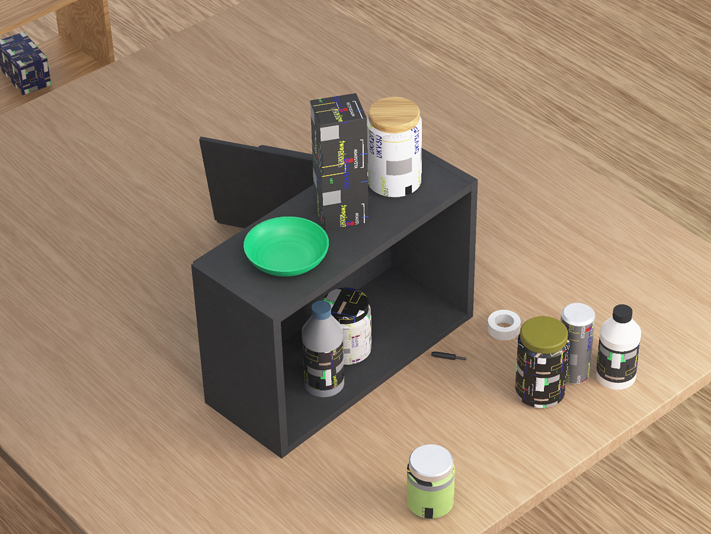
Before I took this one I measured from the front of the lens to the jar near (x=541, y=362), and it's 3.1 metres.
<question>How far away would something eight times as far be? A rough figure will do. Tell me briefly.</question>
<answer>That would be 24.8 metres.</answer>
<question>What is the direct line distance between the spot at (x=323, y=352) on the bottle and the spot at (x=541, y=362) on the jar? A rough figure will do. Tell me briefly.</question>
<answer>I get 0.4 metres.</answer>
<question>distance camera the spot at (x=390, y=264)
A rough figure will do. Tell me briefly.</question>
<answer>The depth is 3.4 metres.</answer>
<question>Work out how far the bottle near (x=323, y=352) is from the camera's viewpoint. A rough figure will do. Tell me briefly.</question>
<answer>The depth is 3.1 metres.</answer>
